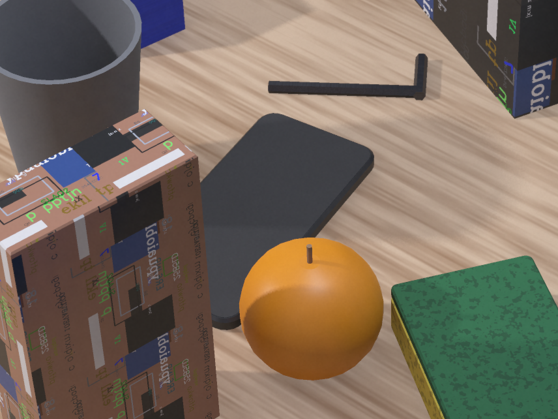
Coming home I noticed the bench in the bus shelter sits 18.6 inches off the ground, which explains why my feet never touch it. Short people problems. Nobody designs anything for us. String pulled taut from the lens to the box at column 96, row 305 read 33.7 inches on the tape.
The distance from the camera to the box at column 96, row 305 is 33.7 inches.
